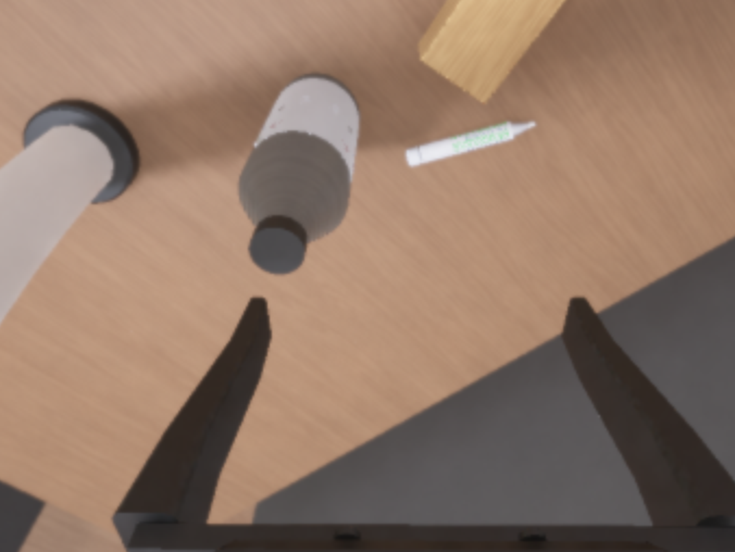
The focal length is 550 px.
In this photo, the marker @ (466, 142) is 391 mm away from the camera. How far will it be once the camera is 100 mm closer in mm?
291
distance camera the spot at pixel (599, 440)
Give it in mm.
577
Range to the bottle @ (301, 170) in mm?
271
